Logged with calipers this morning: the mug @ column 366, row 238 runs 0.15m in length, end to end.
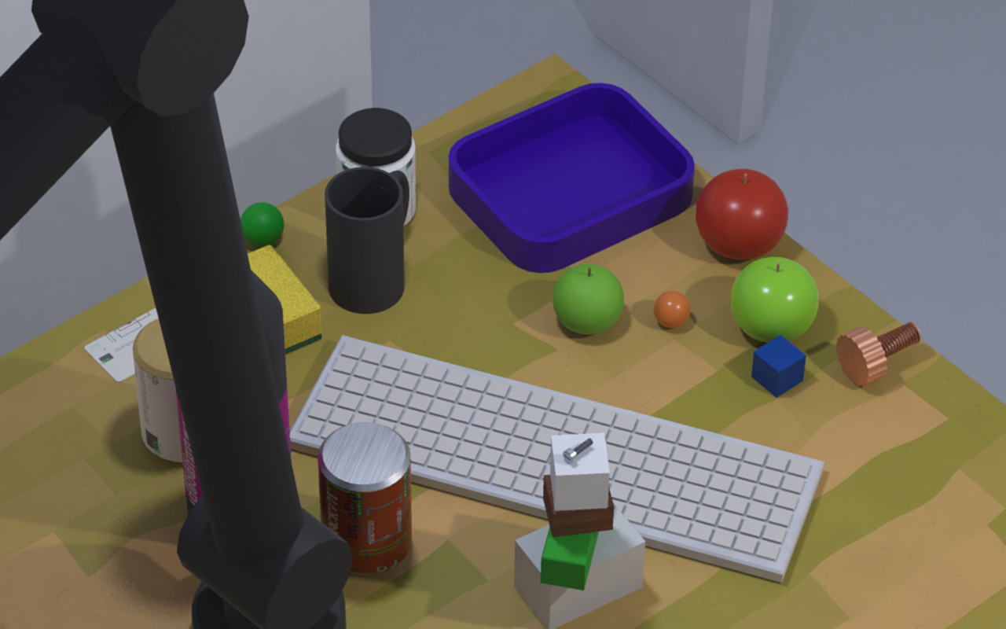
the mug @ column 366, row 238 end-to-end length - 0.15m
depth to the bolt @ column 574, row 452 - 2.74m
